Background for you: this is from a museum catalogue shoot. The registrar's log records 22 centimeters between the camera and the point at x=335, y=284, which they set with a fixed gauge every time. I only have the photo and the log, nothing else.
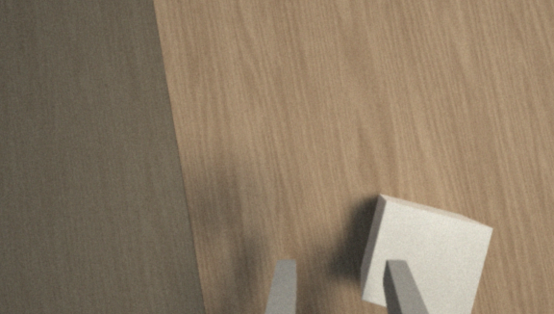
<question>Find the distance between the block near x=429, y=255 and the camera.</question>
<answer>That's 15.7 centimeters.</answer>
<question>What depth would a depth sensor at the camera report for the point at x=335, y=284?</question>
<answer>22 centimeters.</answer>
